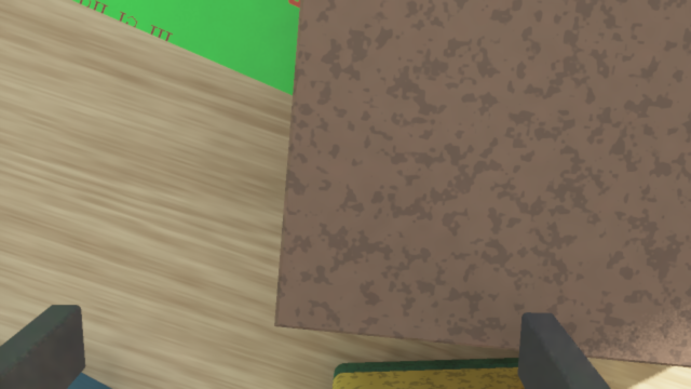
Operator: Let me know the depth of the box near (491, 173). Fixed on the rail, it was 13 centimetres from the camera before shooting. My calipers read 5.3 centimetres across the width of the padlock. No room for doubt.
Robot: 13 centimetres
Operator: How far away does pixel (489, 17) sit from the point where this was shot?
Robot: 12.5 centimetres
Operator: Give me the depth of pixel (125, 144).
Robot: 18.5 centimetres
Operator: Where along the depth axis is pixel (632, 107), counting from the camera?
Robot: 12.7 centimetres
